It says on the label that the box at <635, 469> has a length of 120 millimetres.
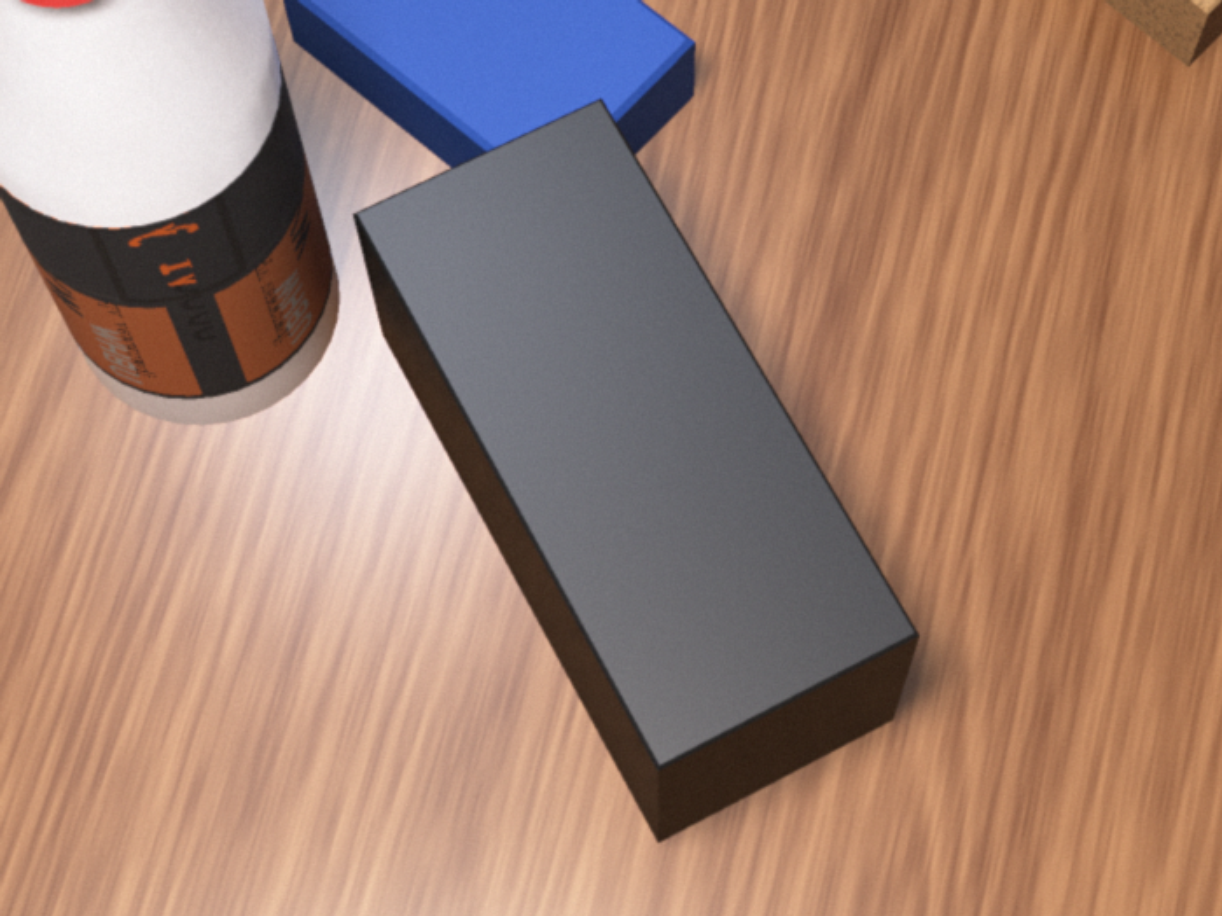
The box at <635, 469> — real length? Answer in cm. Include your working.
Physical size = 12.0 cm (as stated)
No estimate is needed, so the answer is 12.0 cm.
